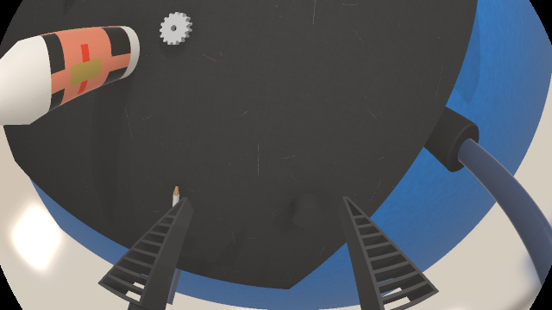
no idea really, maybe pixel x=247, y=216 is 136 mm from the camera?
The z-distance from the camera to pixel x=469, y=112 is 790 mm.
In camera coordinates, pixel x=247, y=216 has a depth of 263 mm.
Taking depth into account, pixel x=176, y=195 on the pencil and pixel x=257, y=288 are 2669 mm apart.
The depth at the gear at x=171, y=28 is 124 mm.
